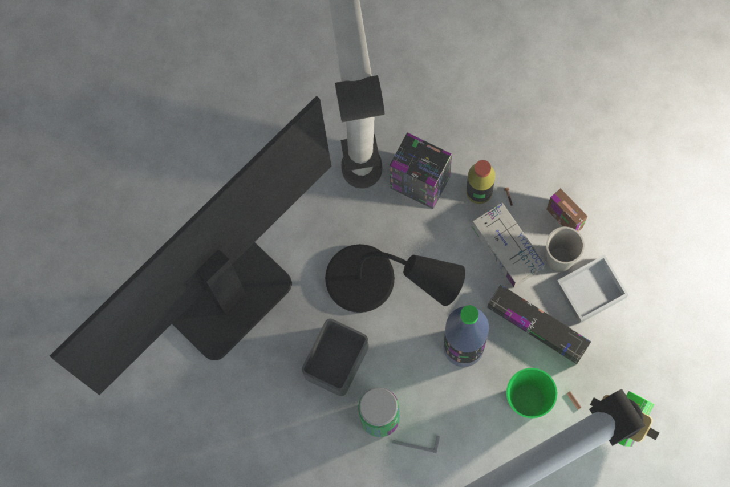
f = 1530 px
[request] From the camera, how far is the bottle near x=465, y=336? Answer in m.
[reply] 2.64
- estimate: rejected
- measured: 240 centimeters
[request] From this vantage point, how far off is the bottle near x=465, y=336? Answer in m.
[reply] 2.4
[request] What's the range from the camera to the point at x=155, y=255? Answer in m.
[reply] 2.18
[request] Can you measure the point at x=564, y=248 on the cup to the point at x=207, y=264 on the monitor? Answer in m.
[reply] 0.64
